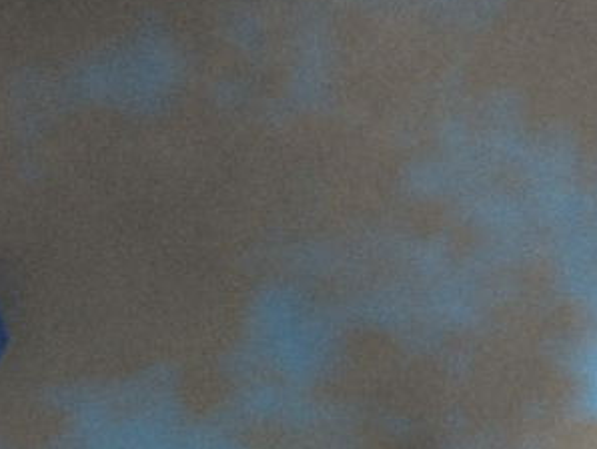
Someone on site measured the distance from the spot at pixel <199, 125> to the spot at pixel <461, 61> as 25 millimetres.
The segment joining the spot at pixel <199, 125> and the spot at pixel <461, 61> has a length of 25 millimetres.
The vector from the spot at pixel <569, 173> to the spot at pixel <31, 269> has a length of 53 millimetres.
